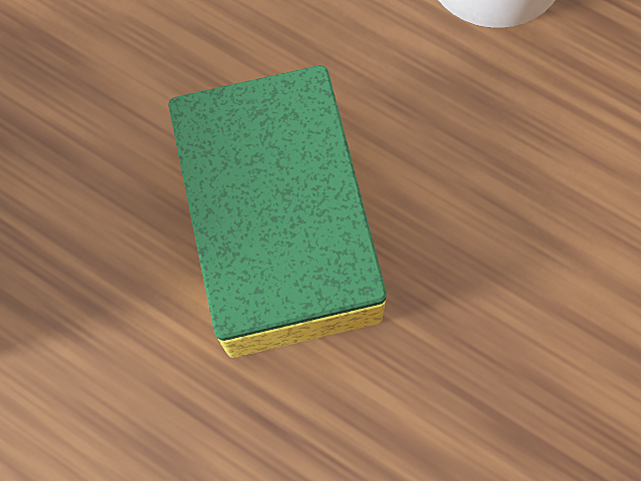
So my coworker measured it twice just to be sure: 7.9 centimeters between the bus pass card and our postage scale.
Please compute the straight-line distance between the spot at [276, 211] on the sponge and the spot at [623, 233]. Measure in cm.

around 13.5 centimeters

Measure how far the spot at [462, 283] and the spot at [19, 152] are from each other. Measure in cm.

around 18.2 centimeters

